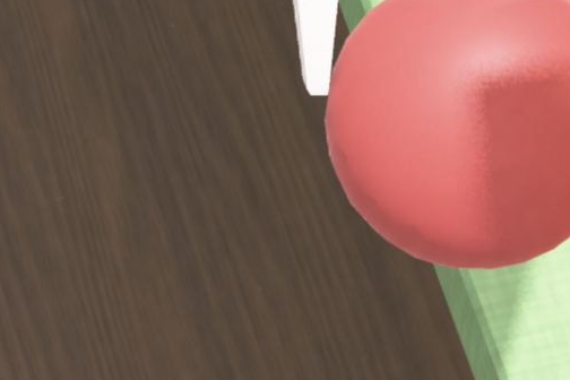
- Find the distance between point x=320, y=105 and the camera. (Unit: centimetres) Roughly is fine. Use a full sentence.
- The distance between the lens and point x=320, y=105 is 231 centimeters.
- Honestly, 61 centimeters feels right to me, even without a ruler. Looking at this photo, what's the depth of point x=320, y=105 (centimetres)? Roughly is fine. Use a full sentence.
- In camera coordinates, point x=320, y=105 has a depth of 231 centimeters.
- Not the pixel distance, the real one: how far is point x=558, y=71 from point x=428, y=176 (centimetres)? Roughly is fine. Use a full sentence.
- As the crow flies, point x=558, y=71 to point x=428, y=176 is 4 centimeters.
